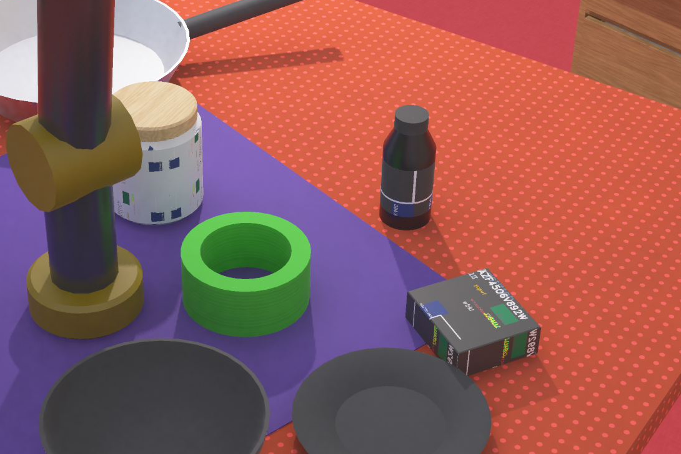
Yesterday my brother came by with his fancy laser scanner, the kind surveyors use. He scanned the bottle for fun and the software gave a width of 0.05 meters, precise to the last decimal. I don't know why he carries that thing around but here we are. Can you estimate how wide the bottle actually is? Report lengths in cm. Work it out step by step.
True size ≈ 5.0 cm (as stated)
So the width is 5.0 cm.
